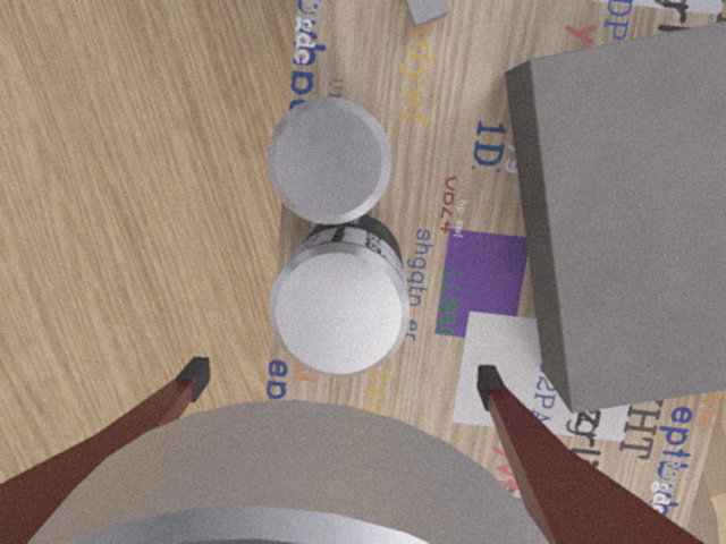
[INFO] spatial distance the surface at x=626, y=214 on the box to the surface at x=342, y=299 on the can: 163 millimeters
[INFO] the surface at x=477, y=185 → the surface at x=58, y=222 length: 1082 millimeters
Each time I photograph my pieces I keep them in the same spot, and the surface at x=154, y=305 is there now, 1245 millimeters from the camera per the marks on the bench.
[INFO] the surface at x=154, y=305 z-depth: 1245 millimeters
